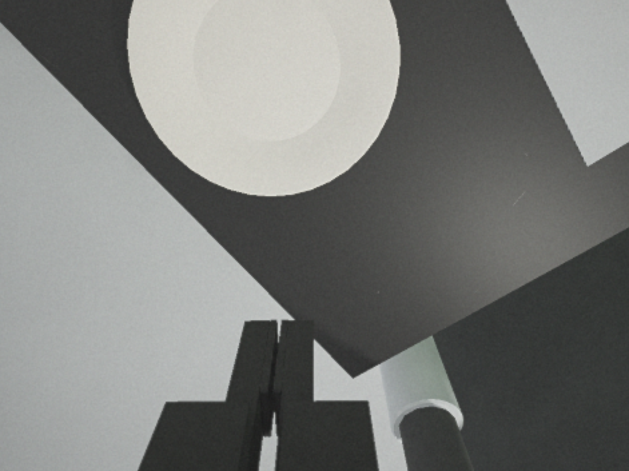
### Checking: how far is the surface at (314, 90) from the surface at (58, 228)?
125.3 centimeters

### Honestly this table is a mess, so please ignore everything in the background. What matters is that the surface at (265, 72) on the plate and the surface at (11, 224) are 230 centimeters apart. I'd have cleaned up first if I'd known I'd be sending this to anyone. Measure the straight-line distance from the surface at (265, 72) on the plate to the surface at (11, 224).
230 centimeters

